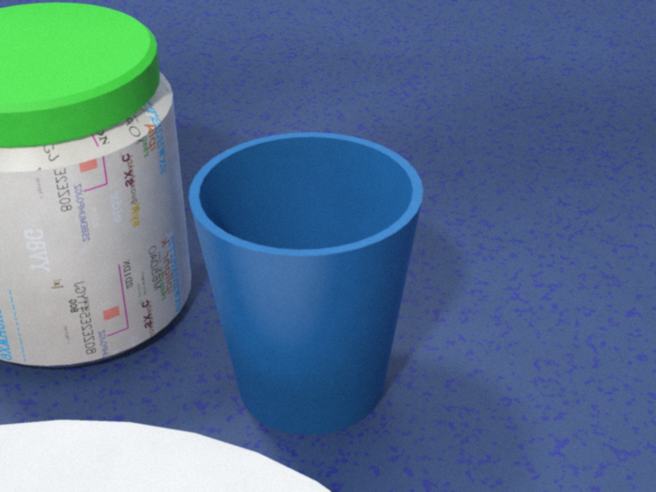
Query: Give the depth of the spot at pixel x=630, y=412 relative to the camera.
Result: That's 36.2 cm.
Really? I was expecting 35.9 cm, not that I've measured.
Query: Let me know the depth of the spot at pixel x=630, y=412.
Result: Maybe 36.2 cm.
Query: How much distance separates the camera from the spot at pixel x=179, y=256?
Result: Maybe 39.1 cm.
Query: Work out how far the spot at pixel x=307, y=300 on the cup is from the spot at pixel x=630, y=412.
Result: About 12.1 cm.
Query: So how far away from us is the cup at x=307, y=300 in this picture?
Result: About 31.5 cm.
